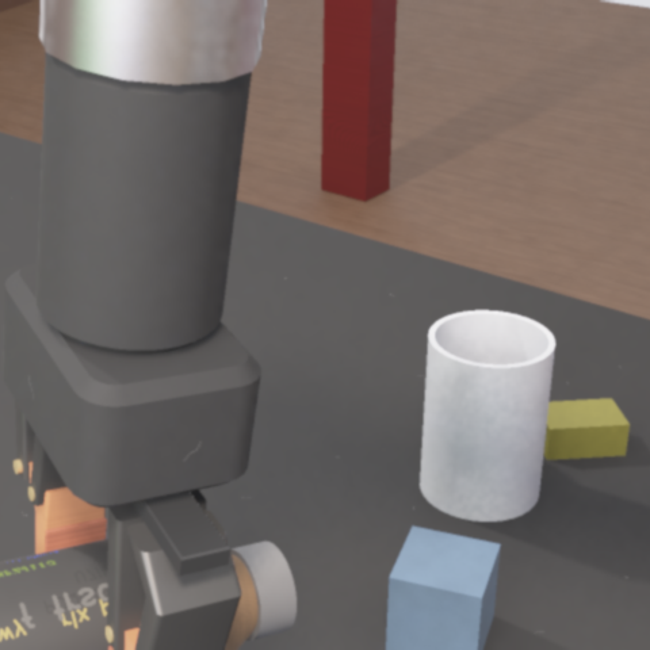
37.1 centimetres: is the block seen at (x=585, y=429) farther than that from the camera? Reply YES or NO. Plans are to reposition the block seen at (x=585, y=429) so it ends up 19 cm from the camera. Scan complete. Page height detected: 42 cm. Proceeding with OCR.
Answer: YES
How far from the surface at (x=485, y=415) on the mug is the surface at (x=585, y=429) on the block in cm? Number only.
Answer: 10.4
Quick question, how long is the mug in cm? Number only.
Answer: 11.3
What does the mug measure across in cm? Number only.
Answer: 6.3
